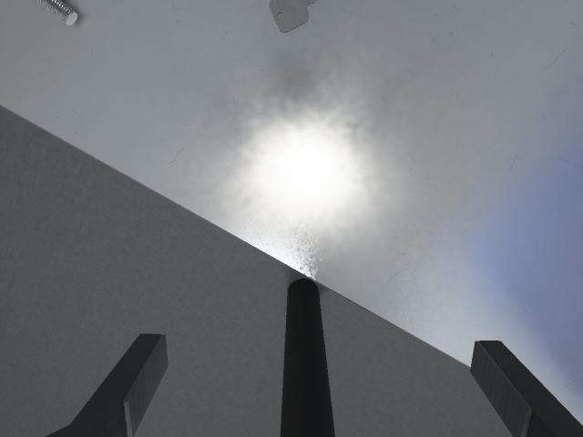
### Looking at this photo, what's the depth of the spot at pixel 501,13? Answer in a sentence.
Seen from the camera, the spot at pixel 501,13 lies at a depth of 12 in.

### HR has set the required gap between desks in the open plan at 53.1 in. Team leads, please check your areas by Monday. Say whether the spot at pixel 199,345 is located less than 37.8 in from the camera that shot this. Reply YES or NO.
NO

